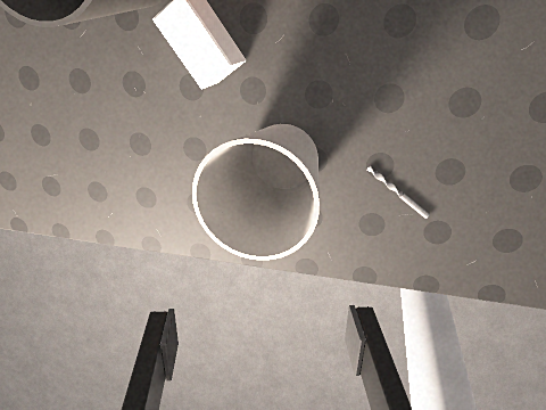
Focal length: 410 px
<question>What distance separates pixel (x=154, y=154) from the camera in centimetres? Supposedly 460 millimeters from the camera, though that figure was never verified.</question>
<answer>I'd say 36.9 cm.</answer>
